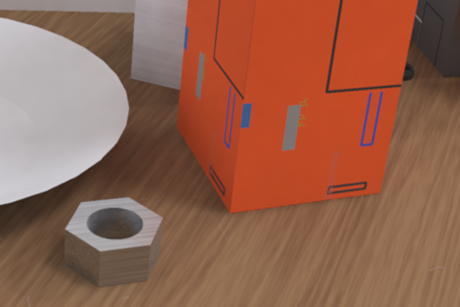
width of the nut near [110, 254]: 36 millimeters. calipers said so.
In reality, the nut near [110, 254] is 36 millimeters wide.
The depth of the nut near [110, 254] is 428 millimeters.
